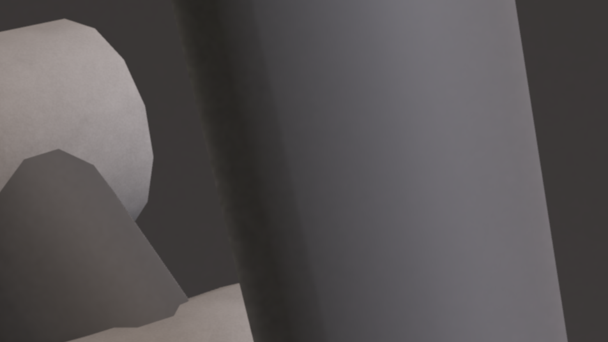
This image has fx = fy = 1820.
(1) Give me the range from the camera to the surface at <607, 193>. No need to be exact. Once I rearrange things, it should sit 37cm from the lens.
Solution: About 138cm from the camera.
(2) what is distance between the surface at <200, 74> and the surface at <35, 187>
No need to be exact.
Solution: I'd say 22cm.
